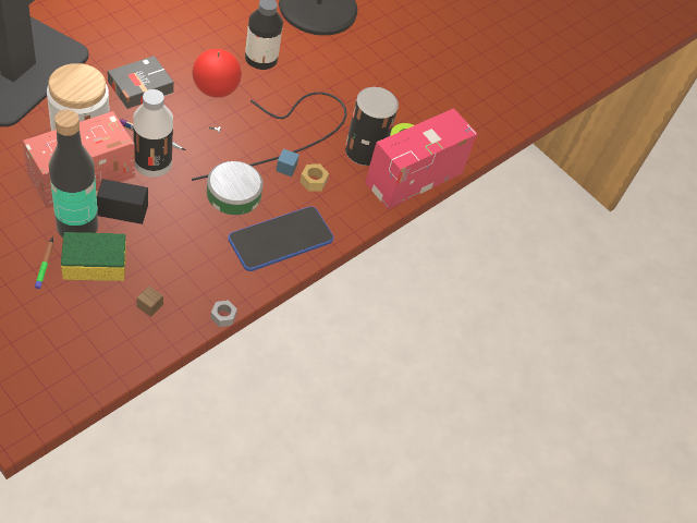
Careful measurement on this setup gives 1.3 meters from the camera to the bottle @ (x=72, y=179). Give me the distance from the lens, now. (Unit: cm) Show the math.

Distance = 130.0 cm, as given
There's nothing to calculate: the depth is 130.0 cm.
